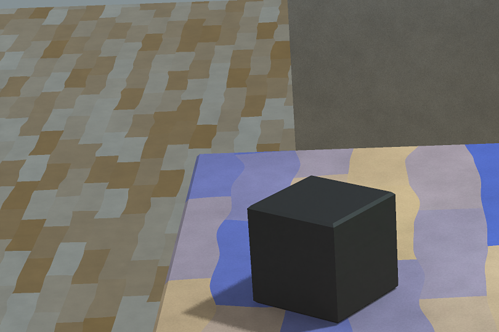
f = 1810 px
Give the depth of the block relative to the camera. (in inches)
30.4 inches
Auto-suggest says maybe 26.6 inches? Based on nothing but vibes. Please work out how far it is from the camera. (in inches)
30.4 inches
